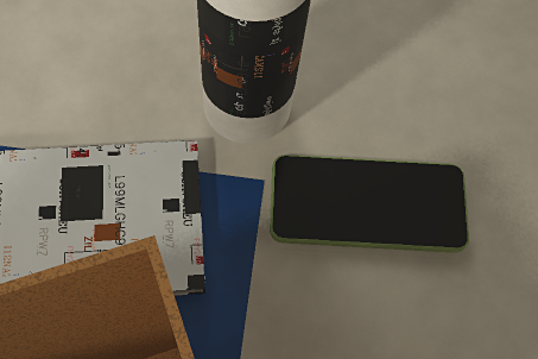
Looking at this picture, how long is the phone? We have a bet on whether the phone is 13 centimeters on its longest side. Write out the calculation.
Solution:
Distance ≈ 48.4 cm
Endpoints: (271, 198), (466, 209)
Apparent span = √((466 - 271)² + (209 - 198)²) = 195 px
Focal length ≈ 600 px
True span = distance × apparent span / focal length = 48.4 × 195 / 600 = 15.7 cm
